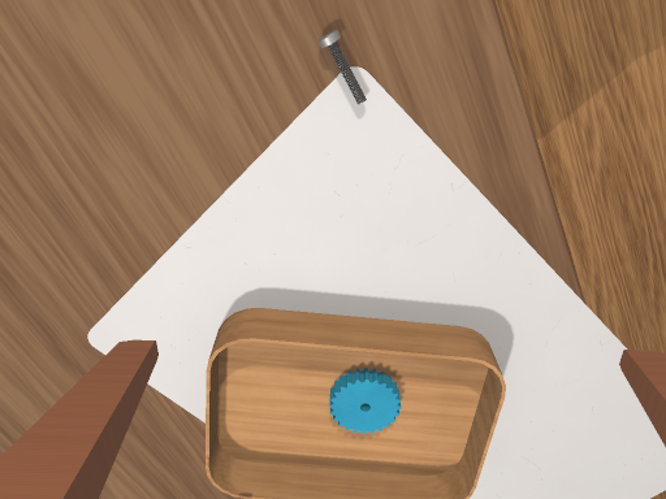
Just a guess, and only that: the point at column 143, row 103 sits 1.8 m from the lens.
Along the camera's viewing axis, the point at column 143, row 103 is 0.31 m out.
